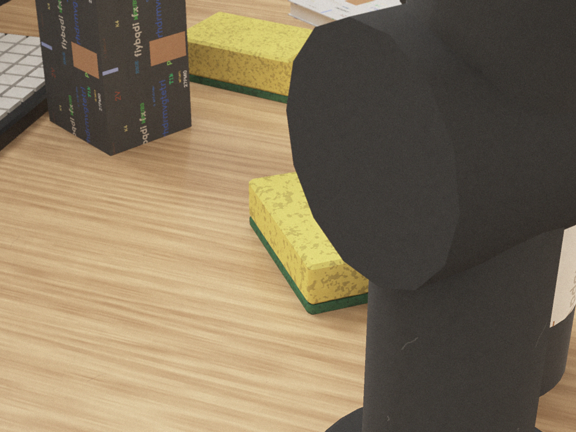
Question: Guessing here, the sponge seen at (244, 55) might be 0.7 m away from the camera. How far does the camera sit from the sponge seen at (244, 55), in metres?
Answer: 0.788 m

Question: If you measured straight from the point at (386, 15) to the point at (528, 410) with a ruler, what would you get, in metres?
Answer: 0.148 m

